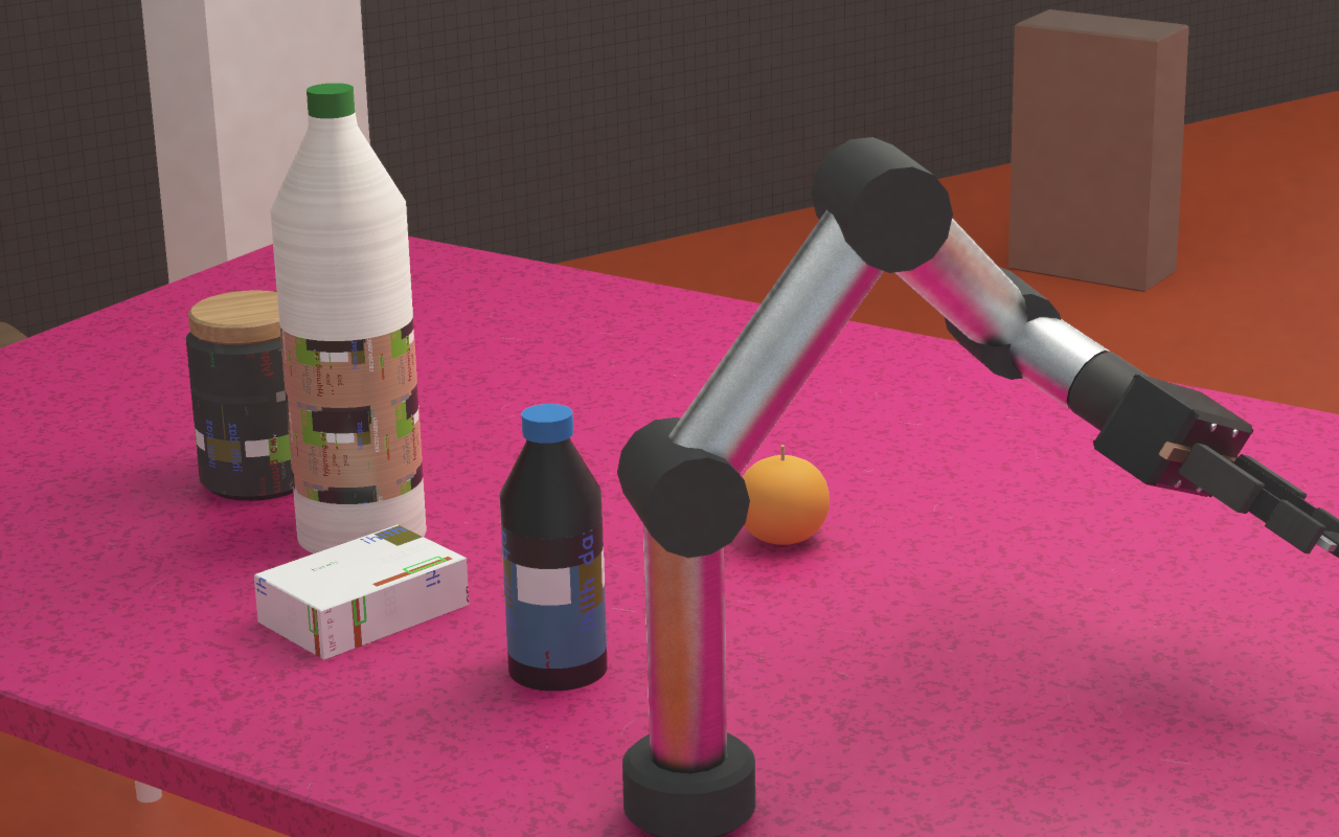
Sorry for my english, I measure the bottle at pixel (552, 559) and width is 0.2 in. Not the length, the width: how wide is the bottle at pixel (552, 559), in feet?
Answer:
That 0.2 in doesn't fit this picture. I'd estimate 0.2 ft.
